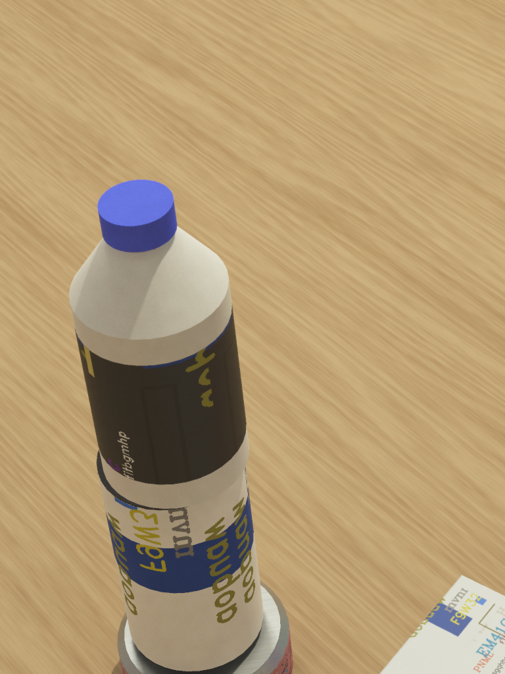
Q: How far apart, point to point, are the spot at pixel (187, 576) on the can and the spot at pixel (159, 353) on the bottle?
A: 5.5 inches
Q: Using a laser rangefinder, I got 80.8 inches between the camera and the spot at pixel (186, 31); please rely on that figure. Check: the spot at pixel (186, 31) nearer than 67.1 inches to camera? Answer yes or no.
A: no
